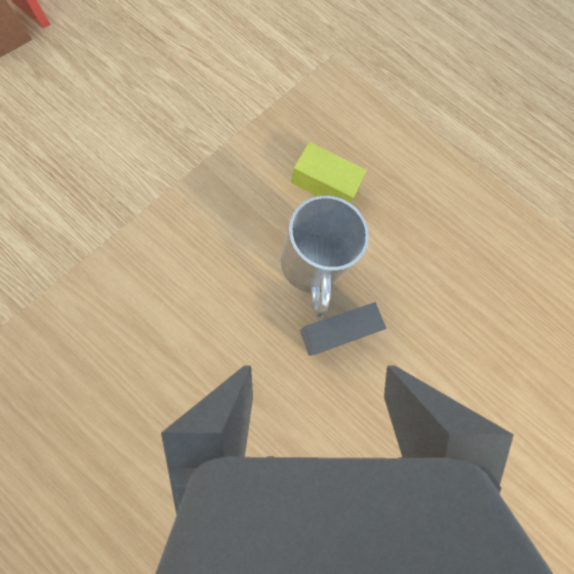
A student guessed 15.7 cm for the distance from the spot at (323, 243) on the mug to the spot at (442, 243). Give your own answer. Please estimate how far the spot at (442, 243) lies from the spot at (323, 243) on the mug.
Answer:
16.2 cm.
